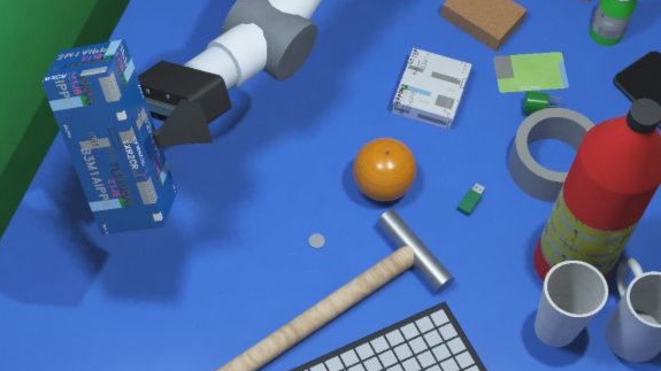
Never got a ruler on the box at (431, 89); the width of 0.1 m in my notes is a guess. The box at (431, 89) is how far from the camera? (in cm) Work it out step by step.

Real span ≈ 7.5 cm
Opposite edges: (402, 79), (461, 97)
Span in the image = √((461 − 402)² + (97 − 79)²) = 62 px
Focal length ≈ 1350 px
Depth = focal length × real span / span in the image = 1350 × 7.5 / 62 = 163.3 cm
